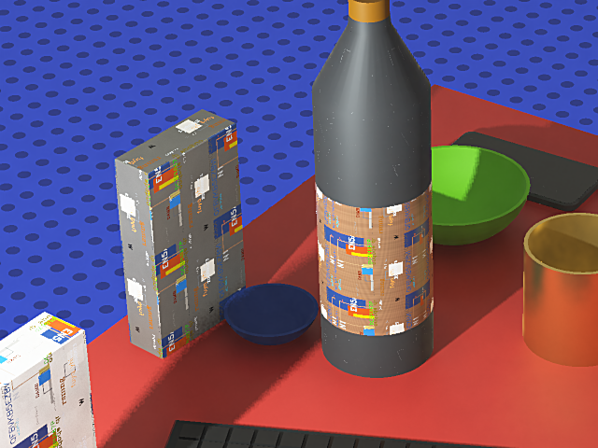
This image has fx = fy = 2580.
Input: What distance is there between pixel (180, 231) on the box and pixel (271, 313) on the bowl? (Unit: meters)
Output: 0.12 metres.
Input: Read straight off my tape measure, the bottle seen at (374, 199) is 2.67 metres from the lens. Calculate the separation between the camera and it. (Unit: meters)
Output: 2.67 metres.
